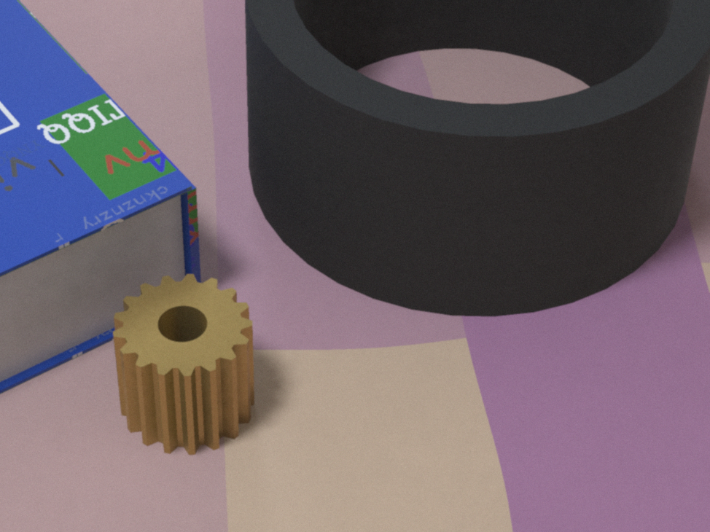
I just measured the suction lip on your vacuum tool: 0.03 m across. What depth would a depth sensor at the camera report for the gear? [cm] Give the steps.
Physical size ~ 2.5 cm
Edge pixels: (116, 366), (253, 363)
Apparent size = sqrt((253 - 116)**2 + (366 - 363)**2) = 137 px
Focal length ~ 1930 px
Distance = focal length * physical size / apparent size = 1930 * 2.5 / 137 = 35.2 cm
